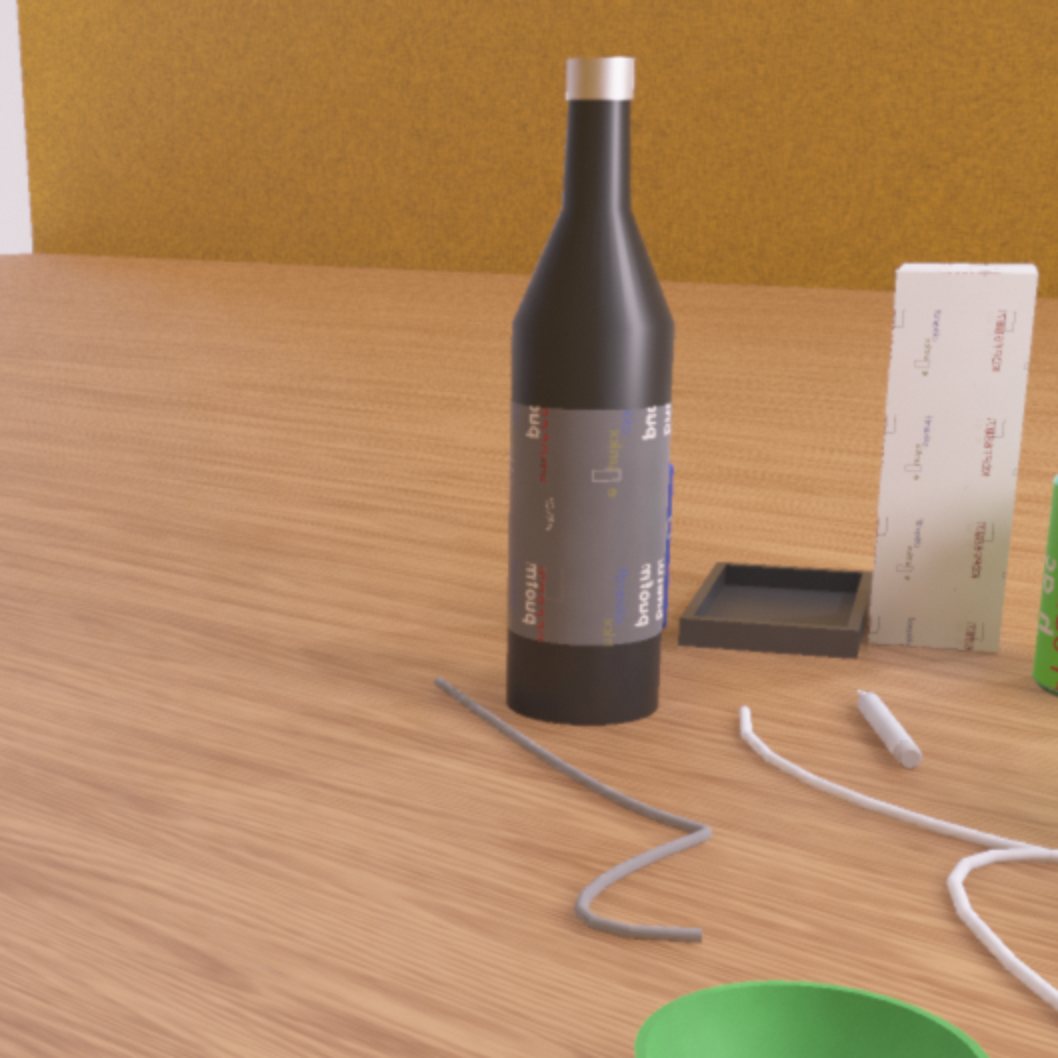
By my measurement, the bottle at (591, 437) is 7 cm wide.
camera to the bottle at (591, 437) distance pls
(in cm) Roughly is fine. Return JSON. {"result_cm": 76}
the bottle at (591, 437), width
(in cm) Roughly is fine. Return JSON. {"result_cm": 7}
